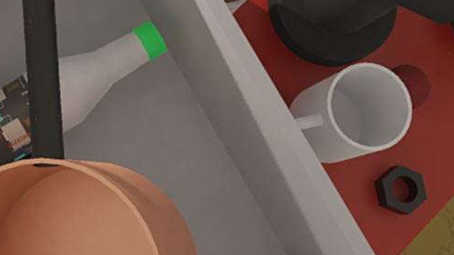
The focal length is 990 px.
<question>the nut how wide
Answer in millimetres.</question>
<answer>around 44 mm</answer>
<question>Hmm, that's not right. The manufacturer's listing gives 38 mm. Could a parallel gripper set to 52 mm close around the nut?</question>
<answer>yes</answer>
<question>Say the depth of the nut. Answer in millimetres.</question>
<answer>around 786 mm</answer>
